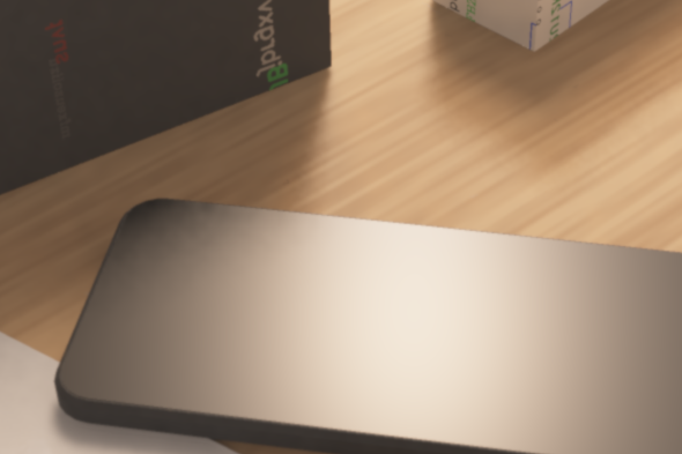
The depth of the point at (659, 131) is 47.8 cm.
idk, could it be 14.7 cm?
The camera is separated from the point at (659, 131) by 47.8 cm.
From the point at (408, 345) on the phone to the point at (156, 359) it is 6.1 cm.
